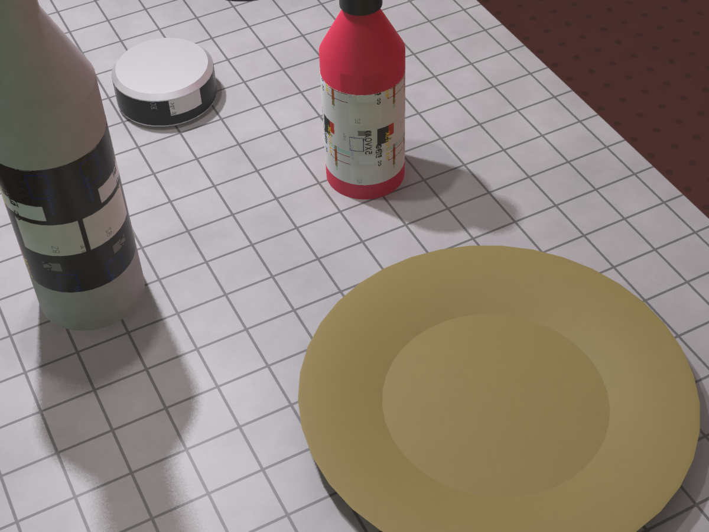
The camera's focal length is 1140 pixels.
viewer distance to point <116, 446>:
72.9 centimetres
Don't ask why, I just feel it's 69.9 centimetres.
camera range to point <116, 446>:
72.9 centimetres
